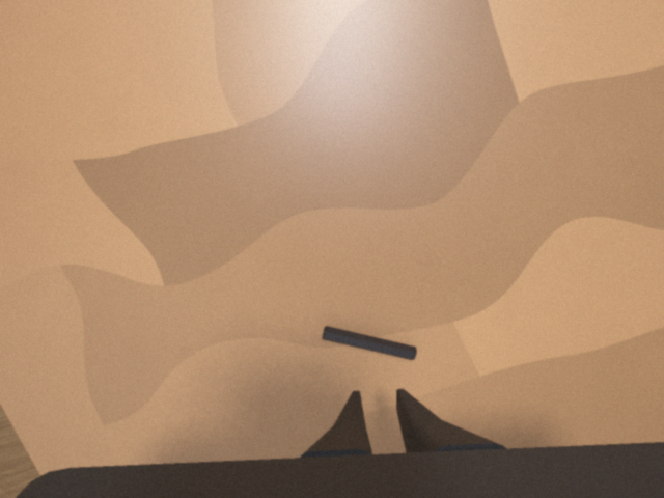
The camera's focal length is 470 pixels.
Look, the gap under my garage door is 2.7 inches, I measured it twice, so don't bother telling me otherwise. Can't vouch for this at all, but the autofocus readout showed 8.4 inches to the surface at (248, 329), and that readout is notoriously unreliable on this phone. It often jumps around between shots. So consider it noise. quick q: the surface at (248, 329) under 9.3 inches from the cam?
yes
